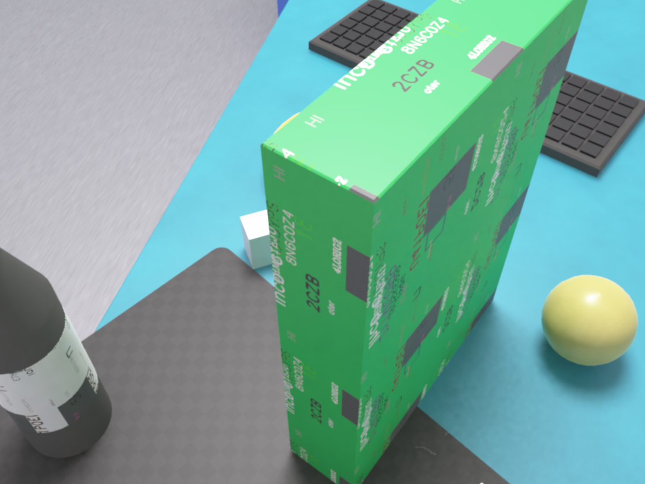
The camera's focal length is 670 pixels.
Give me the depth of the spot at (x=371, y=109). around 26.9 centimeters
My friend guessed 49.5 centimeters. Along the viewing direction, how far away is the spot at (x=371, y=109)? around 26.9 centimeters
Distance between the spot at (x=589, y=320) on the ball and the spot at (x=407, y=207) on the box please around 26.1 centimeters
